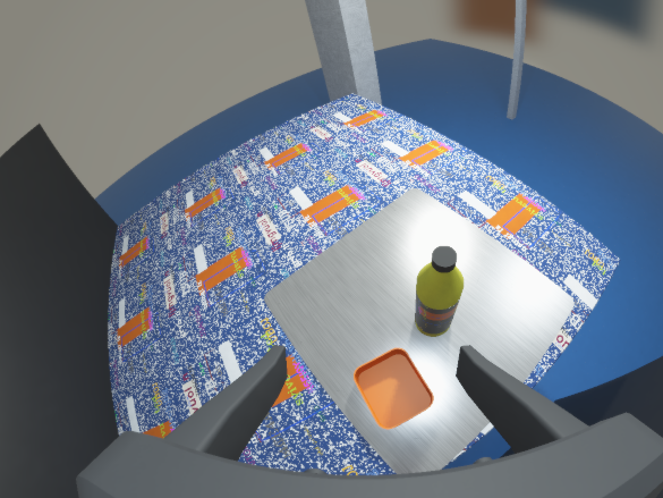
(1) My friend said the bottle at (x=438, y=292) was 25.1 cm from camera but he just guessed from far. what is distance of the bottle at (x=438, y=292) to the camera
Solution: 31.7 cm.
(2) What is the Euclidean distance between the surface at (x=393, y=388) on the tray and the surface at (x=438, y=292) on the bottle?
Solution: 18.6 cm.
